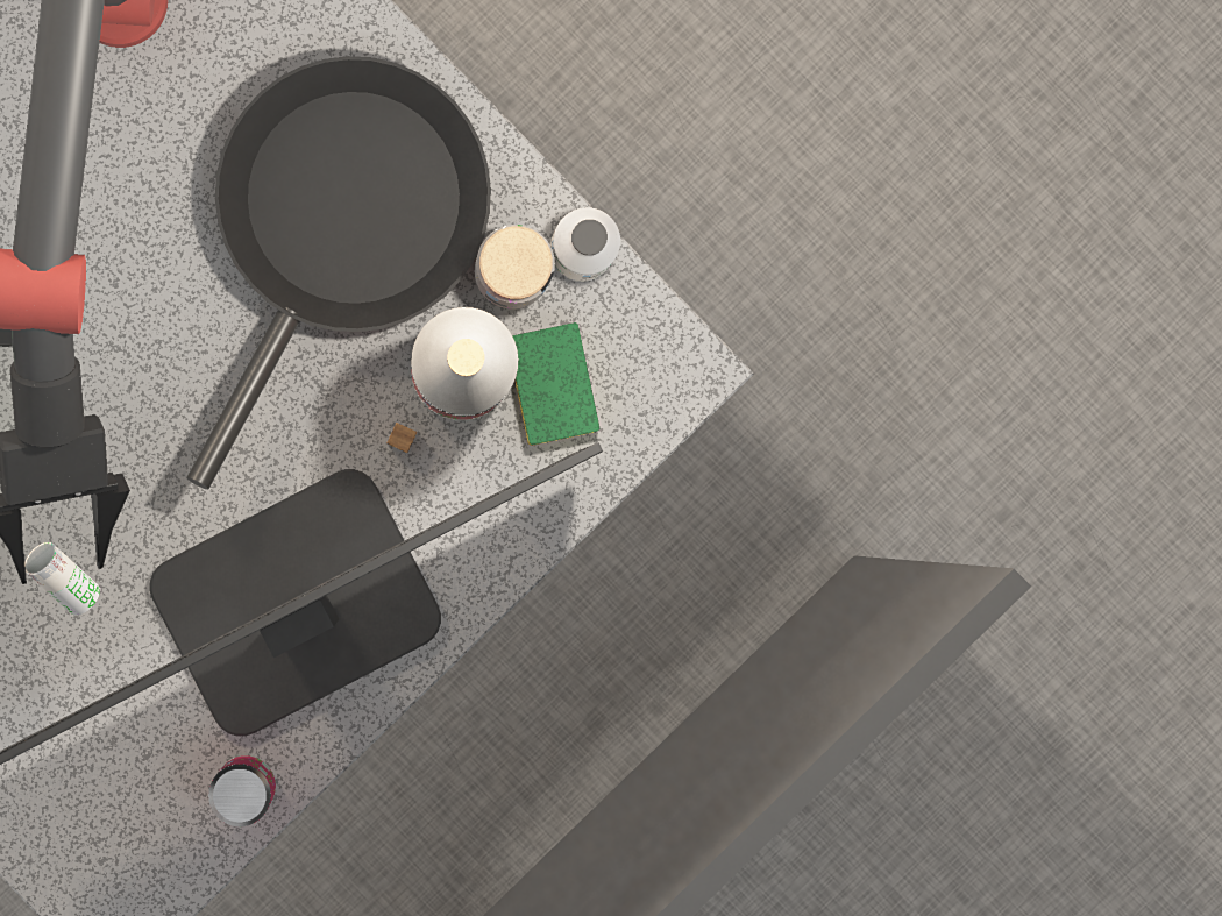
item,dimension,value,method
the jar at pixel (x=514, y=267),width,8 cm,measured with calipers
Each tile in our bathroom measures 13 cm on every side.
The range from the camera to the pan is 427 cm.
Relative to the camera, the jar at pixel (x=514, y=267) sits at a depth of 412 cm.
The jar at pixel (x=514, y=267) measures 8 cm across.
